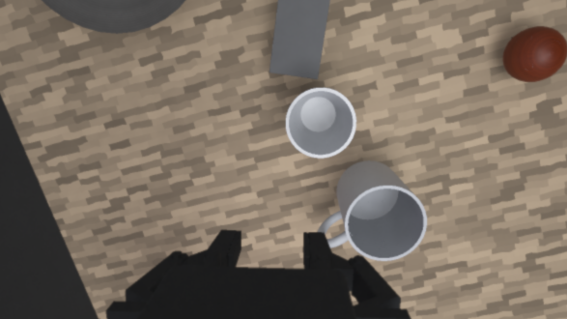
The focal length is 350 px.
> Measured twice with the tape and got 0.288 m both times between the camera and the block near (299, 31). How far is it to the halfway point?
0.144 m
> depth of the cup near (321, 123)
0.33 m
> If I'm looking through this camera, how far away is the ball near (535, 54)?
0.267 m
